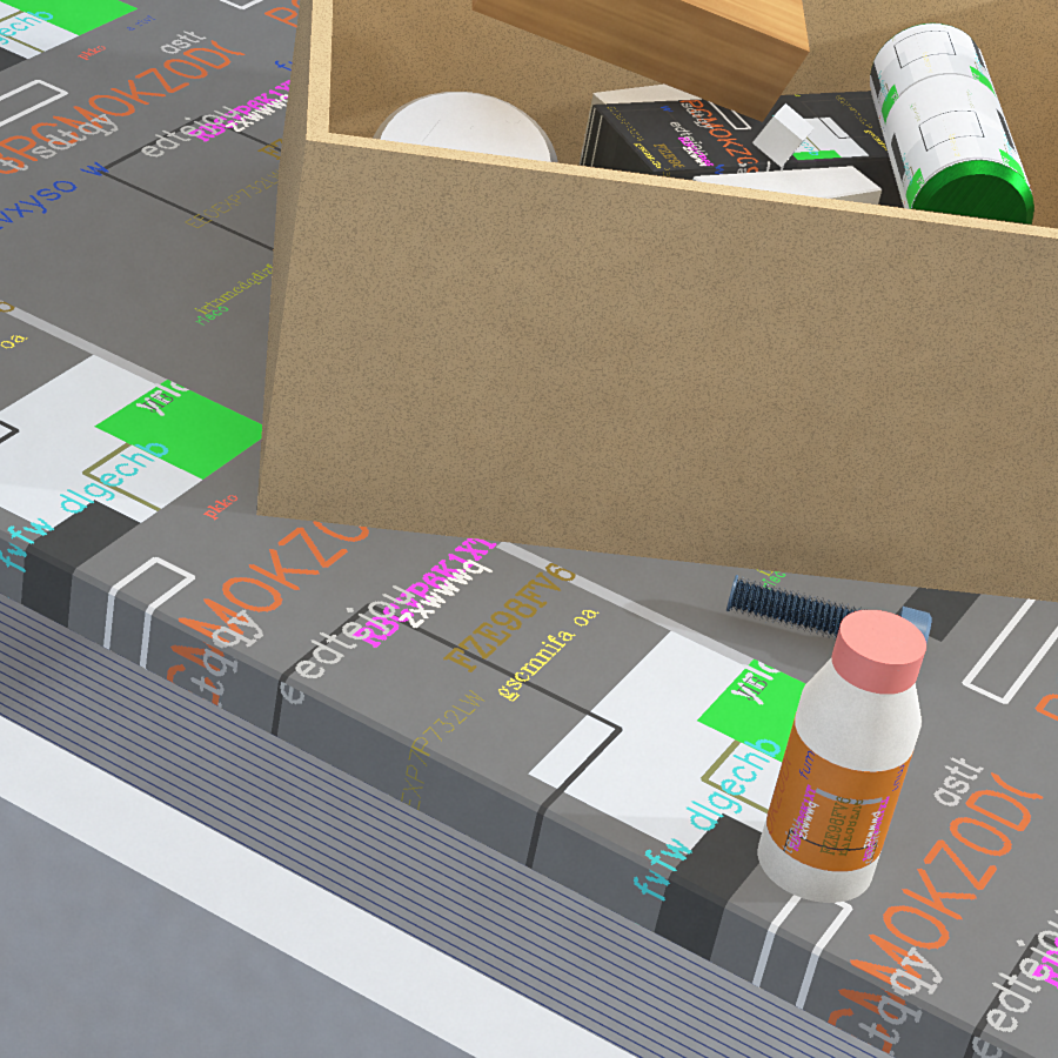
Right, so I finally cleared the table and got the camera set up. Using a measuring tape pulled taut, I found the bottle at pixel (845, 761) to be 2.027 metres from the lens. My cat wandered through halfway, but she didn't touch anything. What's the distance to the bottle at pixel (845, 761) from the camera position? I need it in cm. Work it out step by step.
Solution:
Distance from the camera ≈ 202.7 cm (your figure)
So the depth is 202.7 cm.
